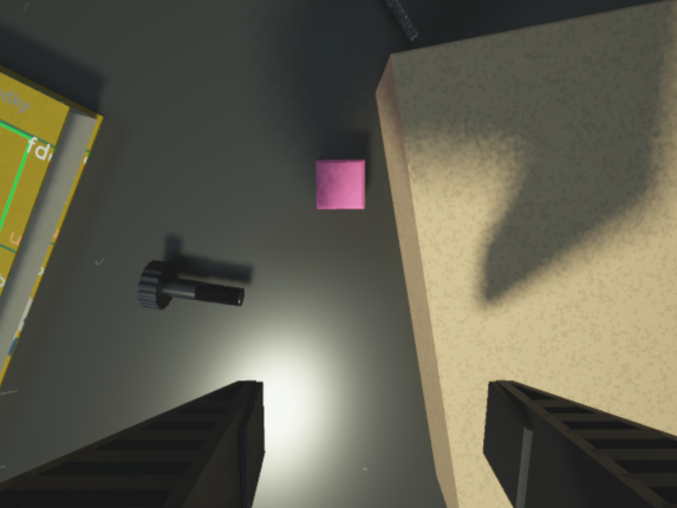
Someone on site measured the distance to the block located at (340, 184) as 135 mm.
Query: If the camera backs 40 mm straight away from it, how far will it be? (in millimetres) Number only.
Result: 175
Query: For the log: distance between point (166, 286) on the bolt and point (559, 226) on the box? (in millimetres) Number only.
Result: 139
